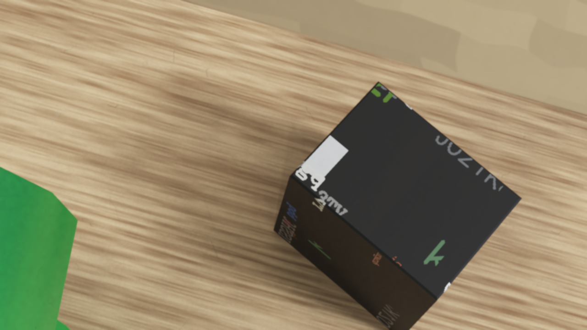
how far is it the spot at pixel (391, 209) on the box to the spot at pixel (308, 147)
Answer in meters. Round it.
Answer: approx. 0.09 metres
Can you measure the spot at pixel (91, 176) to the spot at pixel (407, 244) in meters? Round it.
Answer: approx. 0.15 metres
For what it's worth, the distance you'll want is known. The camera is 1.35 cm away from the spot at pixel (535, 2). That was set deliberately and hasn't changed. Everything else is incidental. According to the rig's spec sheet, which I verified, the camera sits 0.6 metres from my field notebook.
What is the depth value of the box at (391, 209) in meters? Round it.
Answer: approx. 0.41 metres
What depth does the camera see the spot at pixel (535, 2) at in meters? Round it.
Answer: It looks closer to 1.35 metres, so I'd double-check that 1.35 cm.
